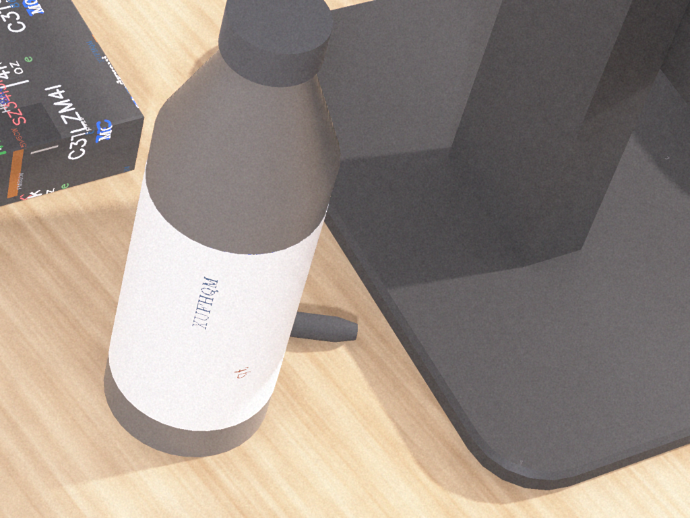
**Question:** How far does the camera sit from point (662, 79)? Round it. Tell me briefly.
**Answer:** About 35 inches from the camera.

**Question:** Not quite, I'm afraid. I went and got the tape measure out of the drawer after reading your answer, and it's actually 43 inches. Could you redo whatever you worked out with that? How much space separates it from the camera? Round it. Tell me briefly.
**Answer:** The answer is 43 inches.

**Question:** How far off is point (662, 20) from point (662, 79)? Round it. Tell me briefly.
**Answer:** I get 8 inches.

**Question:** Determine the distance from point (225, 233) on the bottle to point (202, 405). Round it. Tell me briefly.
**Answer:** Straight line: 4 inches.

